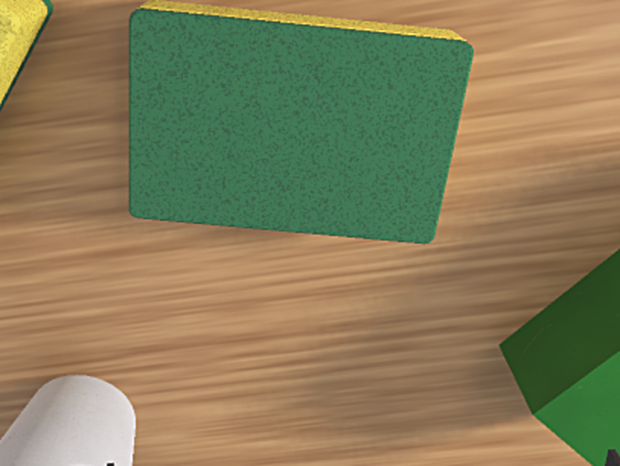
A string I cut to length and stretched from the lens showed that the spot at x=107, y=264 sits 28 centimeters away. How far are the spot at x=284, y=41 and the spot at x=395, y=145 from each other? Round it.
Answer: Approx. 5 centimeters.
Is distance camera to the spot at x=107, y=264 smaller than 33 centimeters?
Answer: Yes.
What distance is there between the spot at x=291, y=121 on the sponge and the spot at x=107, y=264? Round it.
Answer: Approx. 10 centimeters.
